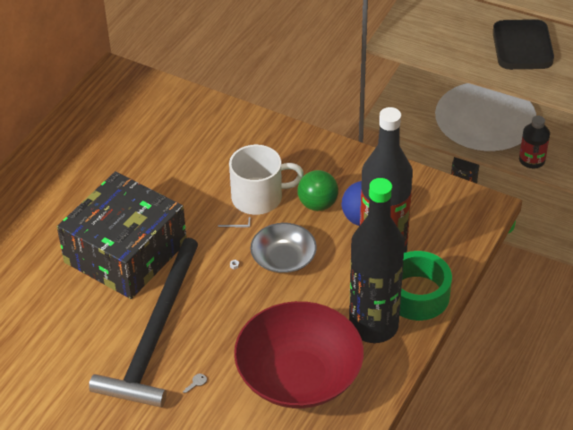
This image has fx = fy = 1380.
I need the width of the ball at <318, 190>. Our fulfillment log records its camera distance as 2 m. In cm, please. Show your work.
Depth ≈ 200.0 cm (given)
Endpoints: (298, 190), (337, 190)
Apparent size = 337 − 298 = 39 px
Actual size = depth × apparent size ÷ focal length = 200.0 × 39 ÷ 1380 = 5.7 cm
